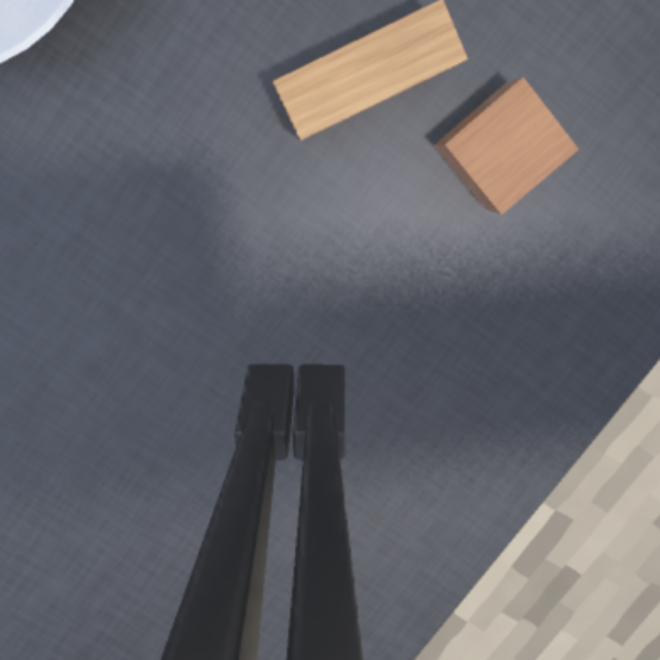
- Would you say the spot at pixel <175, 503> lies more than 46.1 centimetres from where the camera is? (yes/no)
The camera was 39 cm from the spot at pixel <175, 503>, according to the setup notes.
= no
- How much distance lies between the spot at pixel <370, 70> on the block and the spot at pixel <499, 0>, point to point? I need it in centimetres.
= 8.7
